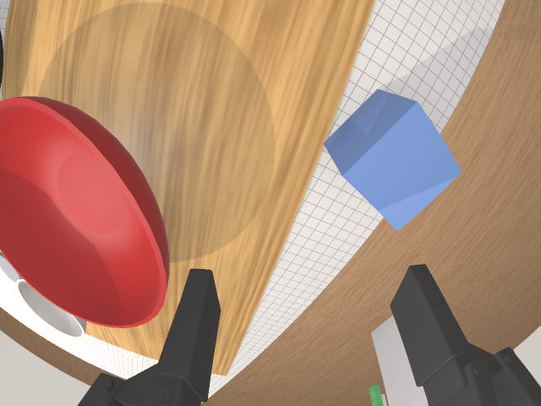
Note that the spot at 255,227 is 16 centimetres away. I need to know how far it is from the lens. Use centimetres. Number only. 16
